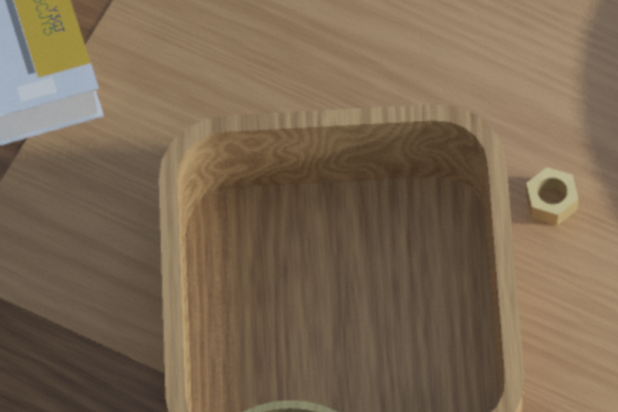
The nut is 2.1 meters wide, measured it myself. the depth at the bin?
Looks like 1.3 meters.

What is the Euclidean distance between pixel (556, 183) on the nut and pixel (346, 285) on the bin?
I'd say 0.1 meters.

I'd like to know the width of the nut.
It looks closer to 0.02 meters, so I'd double-check that 2.1 meters.

